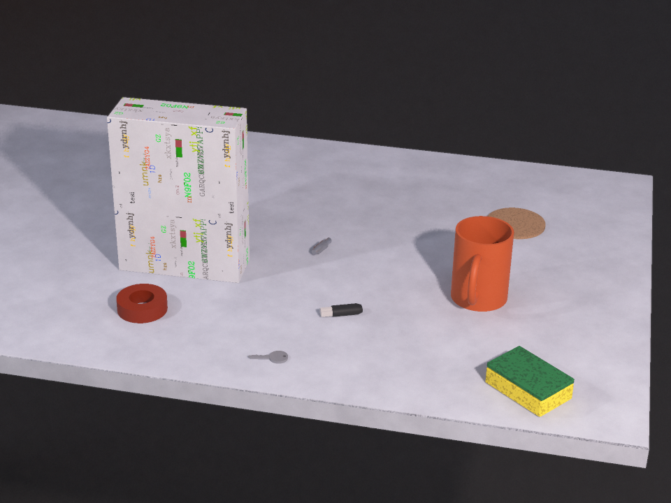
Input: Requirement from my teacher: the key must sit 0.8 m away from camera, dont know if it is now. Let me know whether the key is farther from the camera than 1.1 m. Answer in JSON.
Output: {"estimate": true}
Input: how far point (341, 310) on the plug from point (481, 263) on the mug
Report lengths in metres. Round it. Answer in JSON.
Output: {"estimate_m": 0.2}
